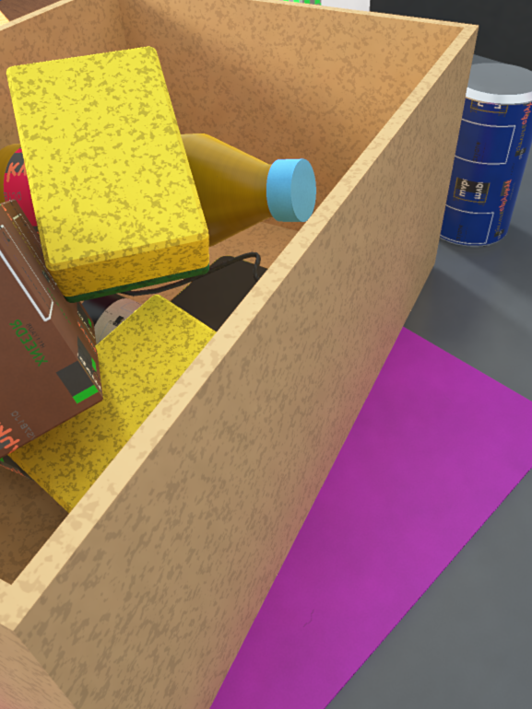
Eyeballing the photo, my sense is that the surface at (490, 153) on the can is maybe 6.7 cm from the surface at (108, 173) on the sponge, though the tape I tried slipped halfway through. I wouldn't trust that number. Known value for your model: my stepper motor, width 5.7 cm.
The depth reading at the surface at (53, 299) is 23.9 cm.
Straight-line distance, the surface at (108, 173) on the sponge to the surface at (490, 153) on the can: 29.2 cm.
